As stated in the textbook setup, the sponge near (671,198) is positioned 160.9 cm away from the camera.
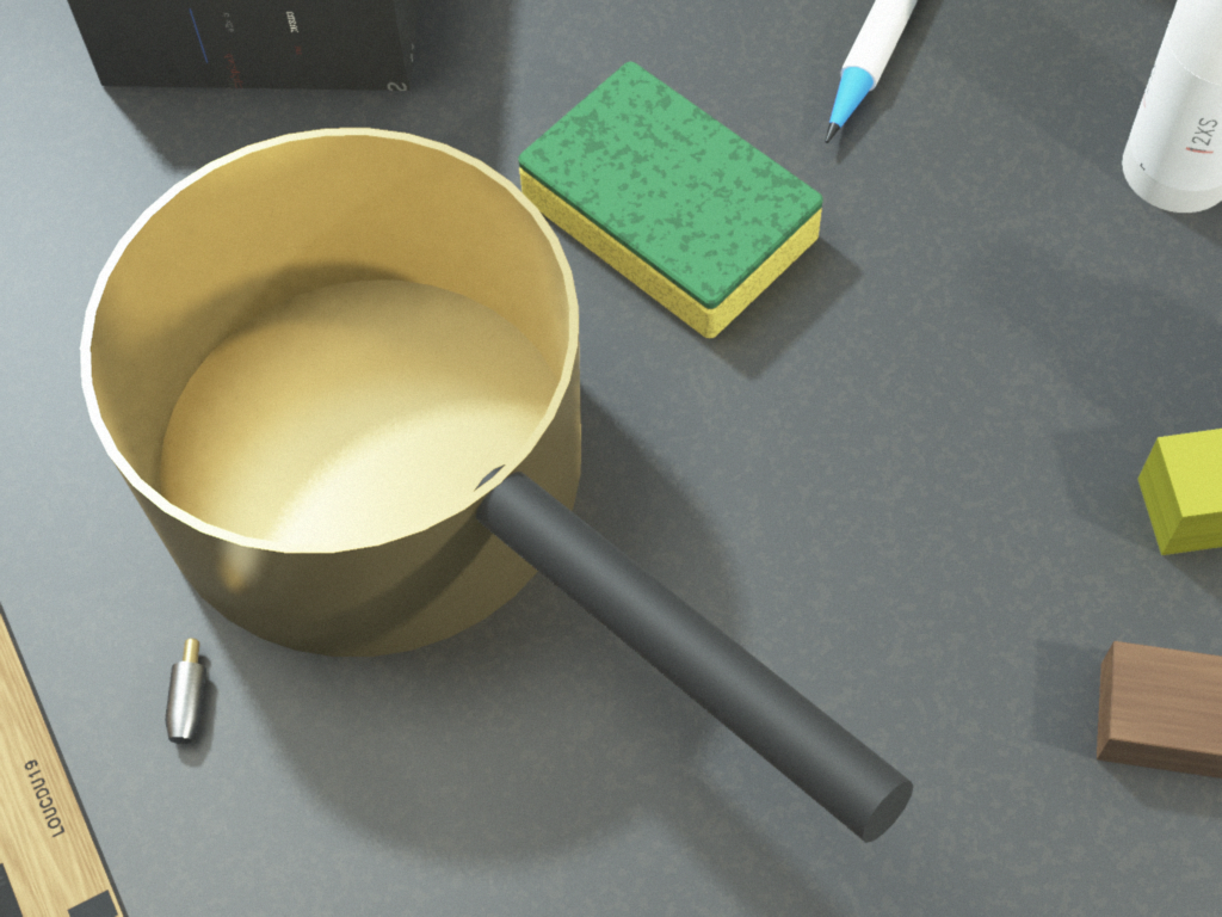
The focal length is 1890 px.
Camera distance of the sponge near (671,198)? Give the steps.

Distance ~ 160.9 cm, as given
No estimate is needed, so the answer is 160.9 cm.
